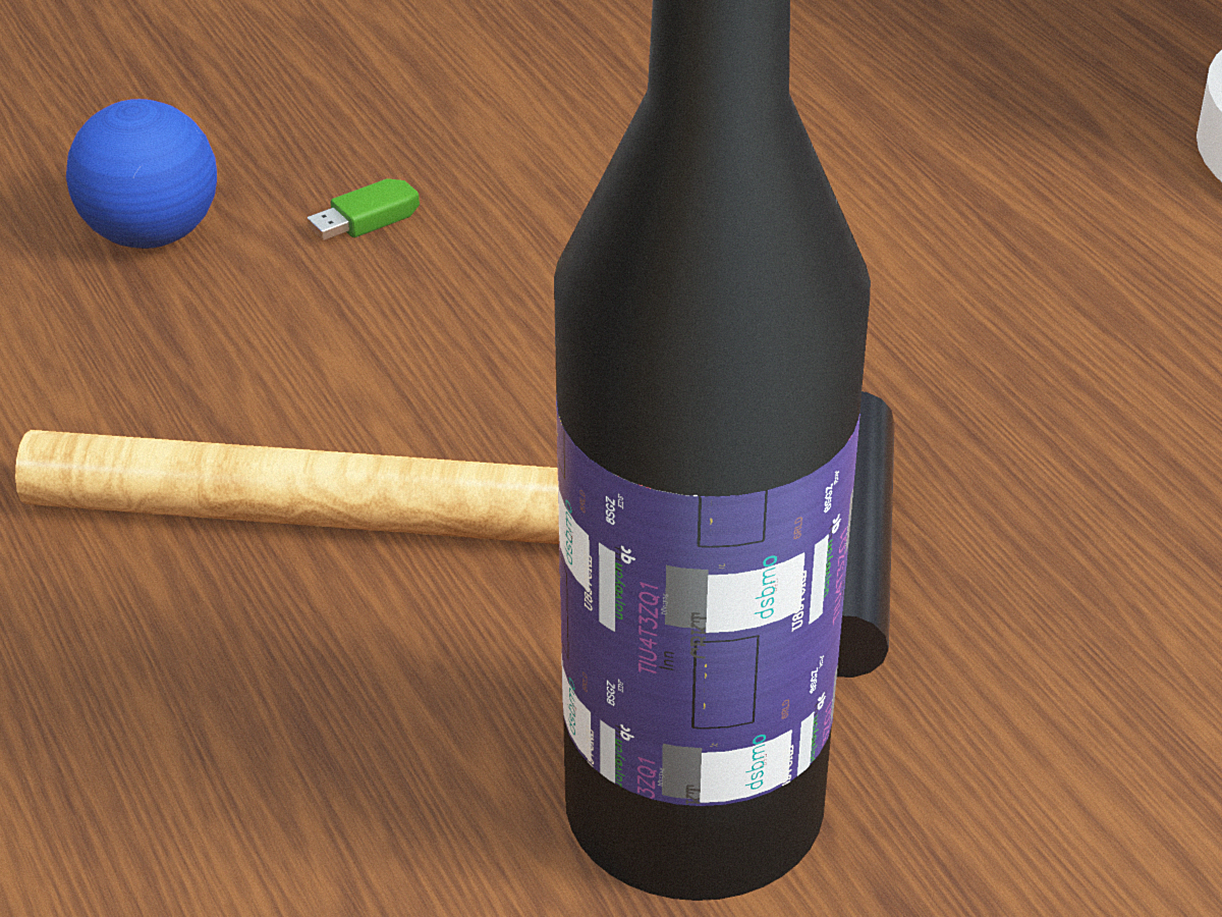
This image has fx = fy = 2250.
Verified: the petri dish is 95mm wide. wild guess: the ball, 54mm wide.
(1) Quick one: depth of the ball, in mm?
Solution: Close to 837mm.
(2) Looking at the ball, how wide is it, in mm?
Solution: It measures about 55mm.
